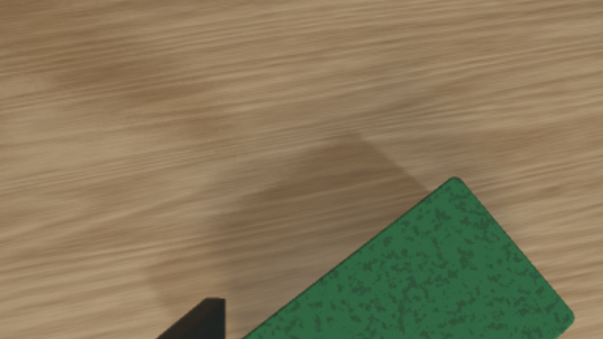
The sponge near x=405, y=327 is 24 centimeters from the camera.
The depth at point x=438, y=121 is 32 centimeters.
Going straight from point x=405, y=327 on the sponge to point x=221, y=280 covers 10 centimeters.
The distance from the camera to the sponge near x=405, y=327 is 24 centimeters.
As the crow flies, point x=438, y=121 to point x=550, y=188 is 7 centimeters.
